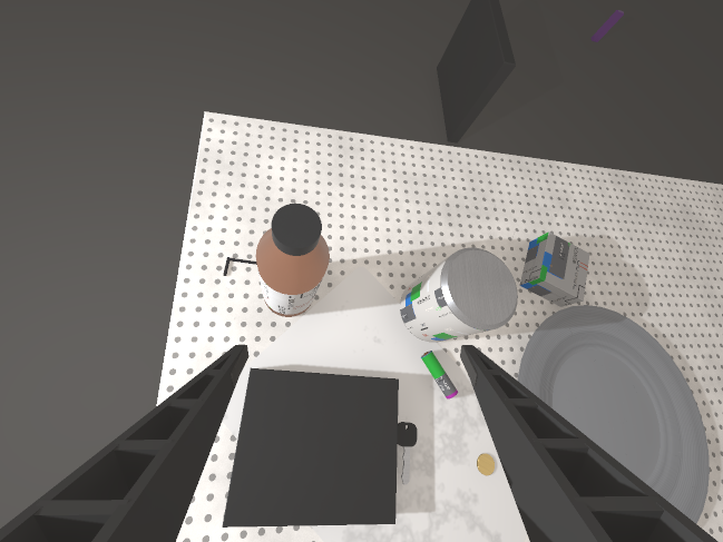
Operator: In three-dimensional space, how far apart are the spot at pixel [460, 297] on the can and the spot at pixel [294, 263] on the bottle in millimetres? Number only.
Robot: 141
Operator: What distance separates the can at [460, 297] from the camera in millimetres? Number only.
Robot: 269
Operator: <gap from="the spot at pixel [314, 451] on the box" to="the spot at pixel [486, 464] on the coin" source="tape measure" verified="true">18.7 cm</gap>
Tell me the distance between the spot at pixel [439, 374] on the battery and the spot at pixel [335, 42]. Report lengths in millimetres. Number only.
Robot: 2071
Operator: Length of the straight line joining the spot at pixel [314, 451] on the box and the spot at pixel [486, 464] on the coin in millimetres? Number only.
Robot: 187
